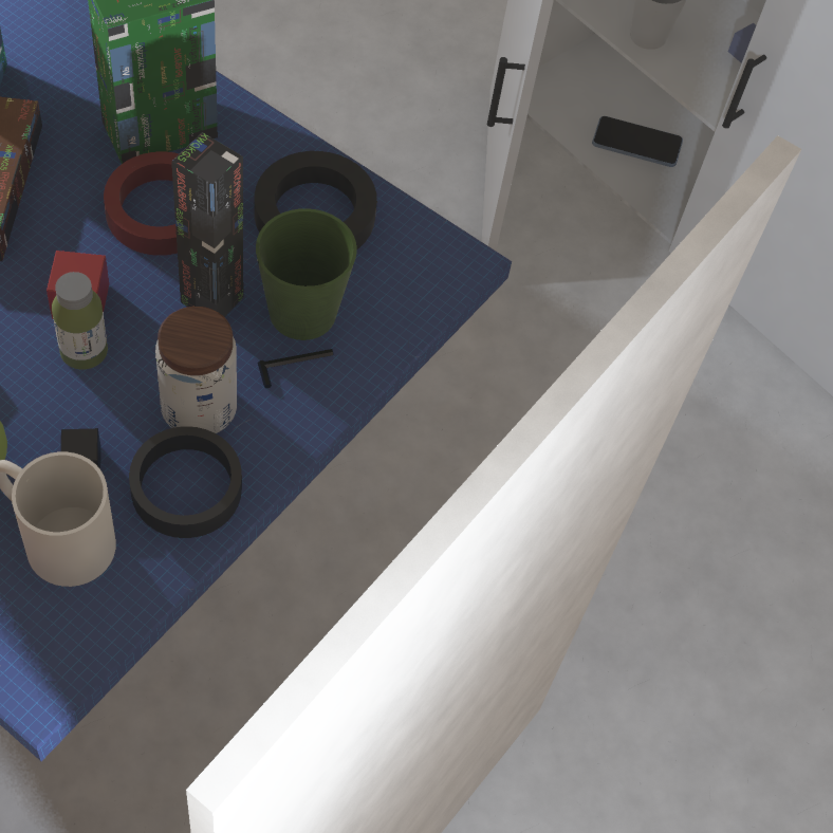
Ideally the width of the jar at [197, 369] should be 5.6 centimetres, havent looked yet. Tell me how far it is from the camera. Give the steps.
Physical size ≈ 6.3 cm
Endpoints: (158, 369), (236, 369)
Apparent size = 236 − 158 = 78 px
Focal length ≈ 1500 px
Depth = focal length × physical size ÷ apparent size = 1500 × 6.3 ÷ 78 = 121.2 cm
